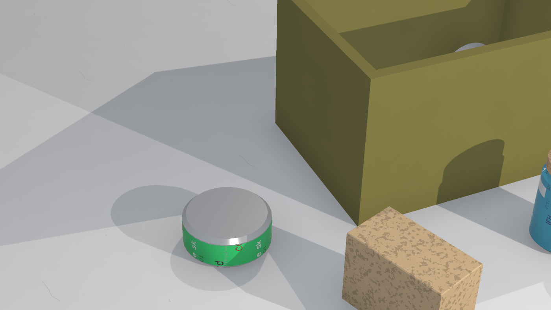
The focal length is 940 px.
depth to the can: 86.7 centimeters.
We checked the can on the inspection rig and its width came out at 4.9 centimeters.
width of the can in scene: 4.9 centimeters.
